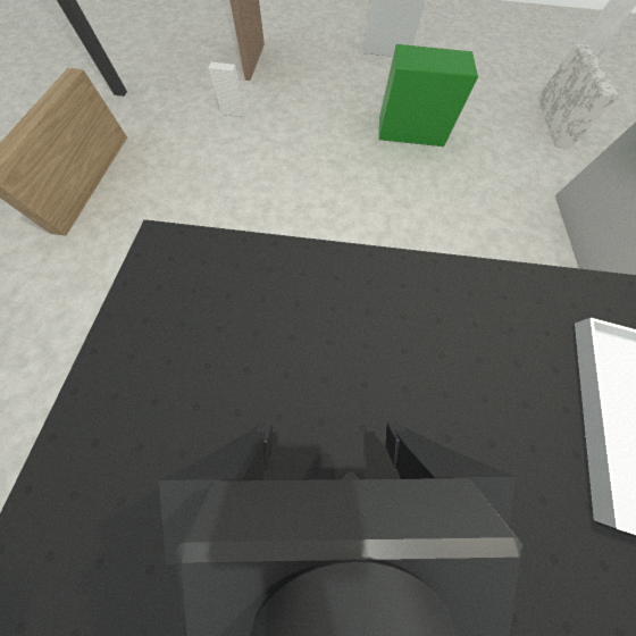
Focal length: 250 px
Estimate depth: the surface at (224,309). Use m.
approx. 0.243 m
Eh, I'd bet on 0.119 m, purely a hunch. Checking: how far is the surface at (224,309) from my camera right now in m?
approx. 0.243 m
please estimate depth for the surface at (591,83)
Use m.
approx. 1.596 m
